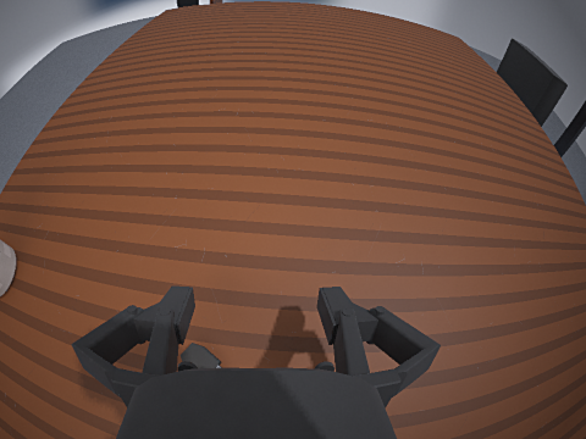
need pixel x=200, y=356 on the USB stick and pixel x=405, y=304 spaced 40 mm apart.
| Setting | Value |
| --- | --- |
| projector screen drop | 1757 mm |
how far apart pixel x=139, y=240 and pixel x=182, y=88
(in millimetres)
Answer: approximately 204 mm
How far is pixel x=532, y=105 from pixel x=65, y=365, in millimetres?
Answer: approximately 2333 mm
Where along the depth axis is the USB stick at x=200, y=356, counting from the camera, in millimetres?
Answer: approximately 130 mm
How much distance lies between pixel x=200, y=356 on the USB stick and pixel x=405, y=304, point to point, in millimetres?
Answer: approximately 133 mm
